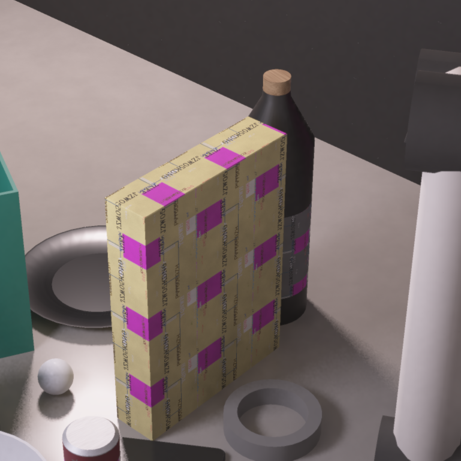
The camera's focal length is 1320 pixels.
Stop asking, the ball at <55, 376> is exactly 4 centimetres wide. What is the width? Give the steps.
Real size = 4.0 cm (given)
Answer: 4.0 cm
